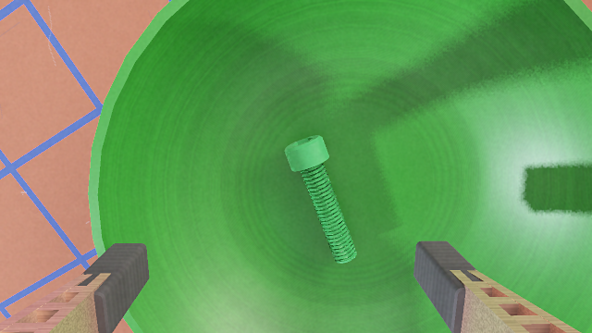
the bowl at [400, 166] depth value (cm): 15
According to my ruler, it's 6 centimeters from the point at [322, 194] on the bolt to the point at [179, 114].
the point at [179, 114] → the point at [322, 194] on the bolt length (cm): 6
